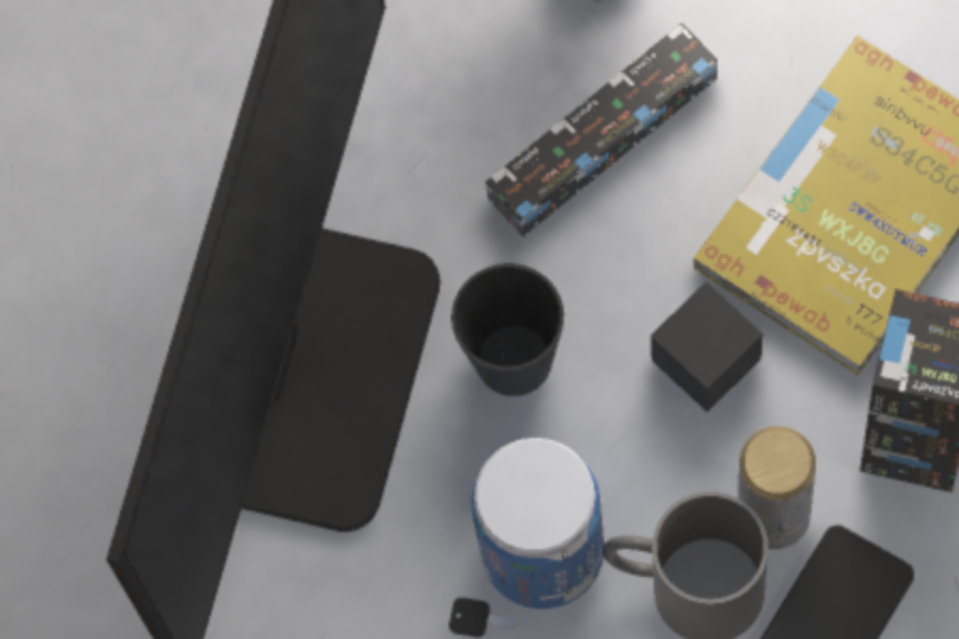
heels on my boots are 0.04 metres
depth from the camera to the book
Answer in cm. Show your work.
Real span ≈ 21.7 cm
Opposite edges: (773, 319), (938, 88)
Span in pixels = sqrt((938 - 773)^2 + (319 - 88)^2) = 284 px
Focal length ≈ 3600 px
Depth = focal length * real span / span in pixels = 3600 * 21.7 / 284 = 275.1 cm
